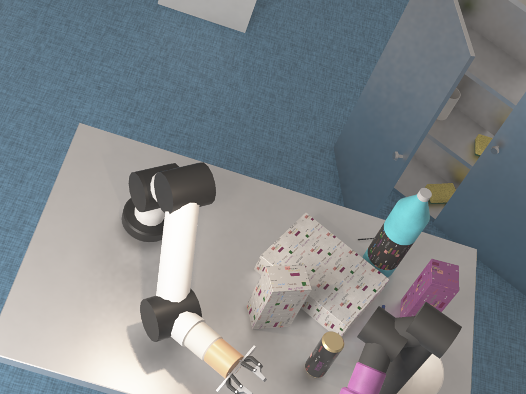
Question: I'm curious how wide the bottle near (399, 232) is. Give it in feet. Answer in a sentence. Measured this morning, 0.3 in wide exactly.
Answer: 0.3 in can't be right. It looks like about 0.3 ft.

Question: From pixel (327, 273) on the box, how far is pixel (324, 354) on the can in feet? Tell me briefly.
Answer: Somewhere around 0.8 ft.

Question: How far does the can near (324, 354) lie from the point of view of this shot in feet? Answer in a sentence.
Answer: The camera is 7.2 ft from the can near (324, 354).

